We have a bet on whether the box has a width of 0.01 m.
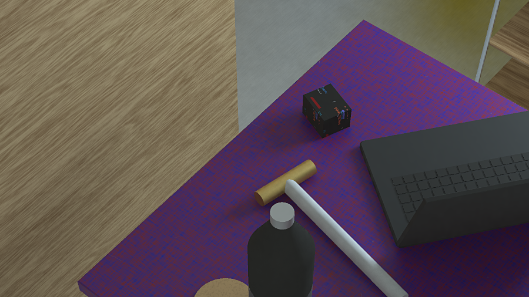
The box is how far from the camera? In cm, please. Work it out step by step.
Real size ≈ 6.8 cm
Edge pixels: (310, 123), (342, 98)
Apparent size = √((342 − 310)² + (123 − 98)²) = 41 px
Focal length ≈ 990 px
Distance from the camera = focal length × real size / apparent size = 990 × 6.8 / 41 = 164.2 cm
